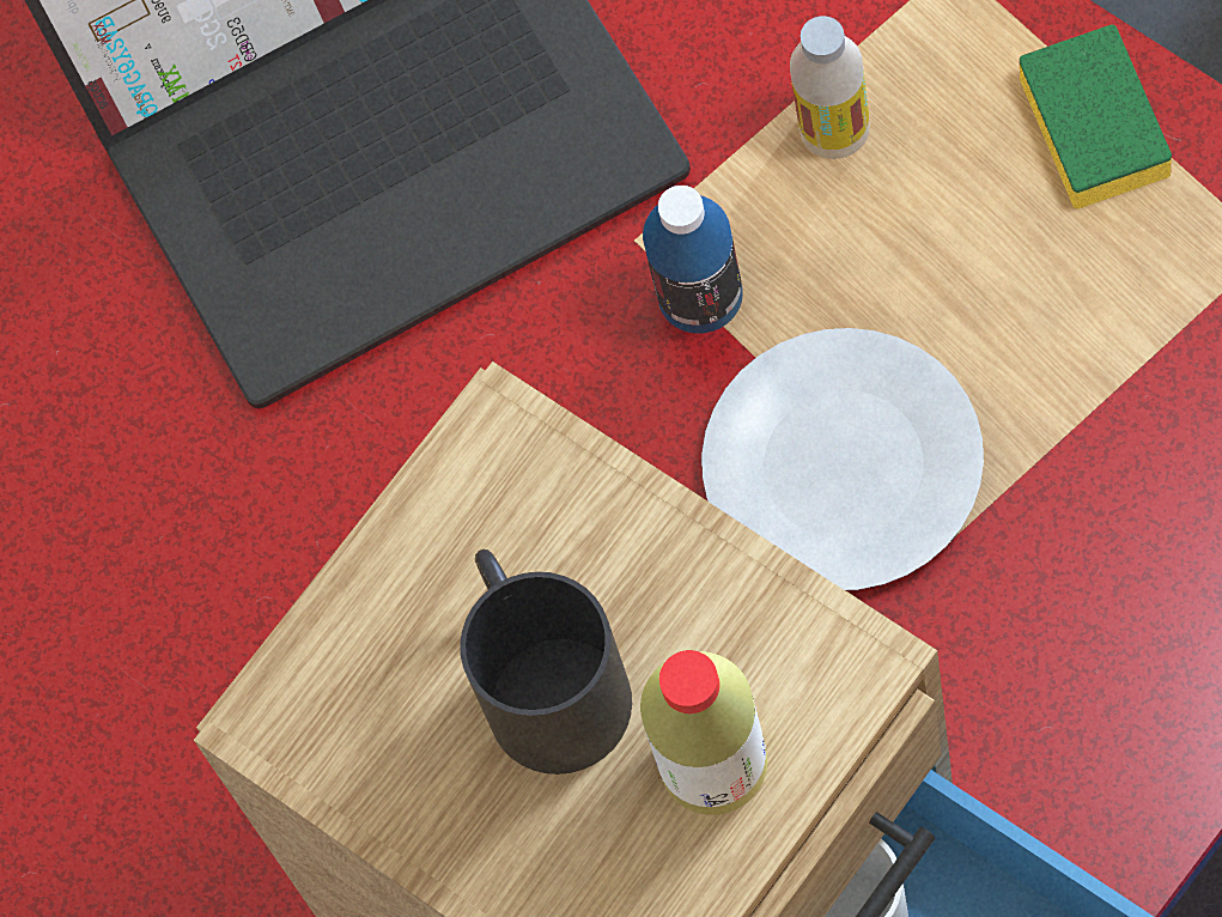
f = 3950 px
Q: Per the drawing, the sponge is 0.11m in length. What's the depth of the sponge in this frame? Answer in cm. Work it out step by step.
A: True span = 11.0 cm (your figure)
Opposite edges: (1063, 41), (1126, 190)
Apparent span = √((1126 − 1063)² + (190 − 41)²) = 162 px
Depth = focal length × true span / apparent span = 3950 × 11.0 / 162 = 268.2 cm
